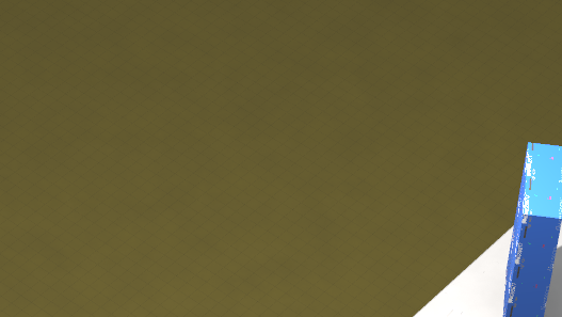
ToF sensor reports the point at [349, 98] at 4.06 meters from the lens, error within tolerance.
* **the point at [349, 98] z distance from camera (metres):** 4.06
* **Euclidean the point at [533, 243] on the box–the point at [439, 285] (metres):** 1.24
